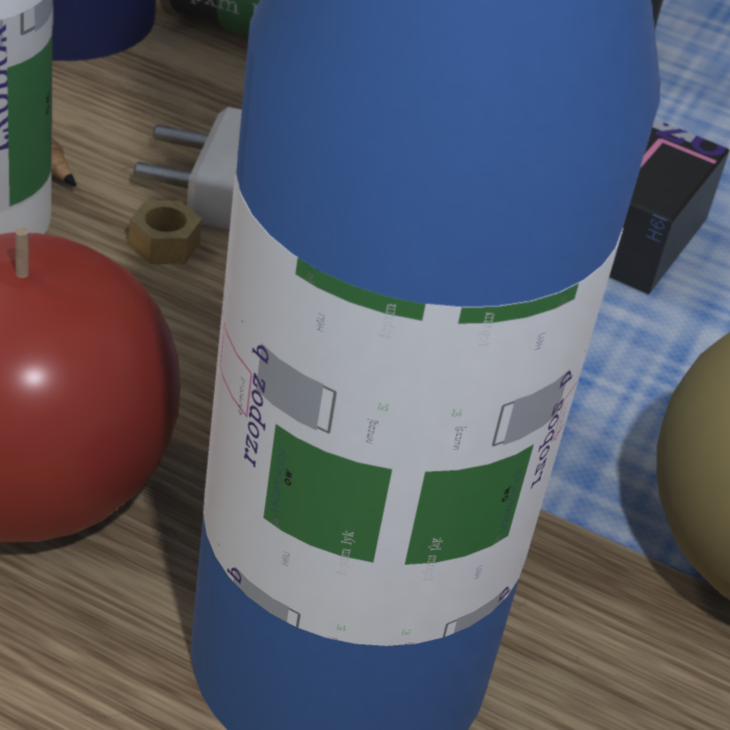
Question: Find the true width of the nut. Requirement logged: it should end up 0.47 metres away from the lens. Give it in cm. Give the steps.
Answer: Distance ≈ 40.2 cm
Endpoints: (129, 232), (200, 232)
Span in pixels = 200 - 129 = 71 px
Focal length ≈ 1580 px
Real span = distance * span in pixels / focal length = 40.2 * 71 / 1580 = 1.8 cm
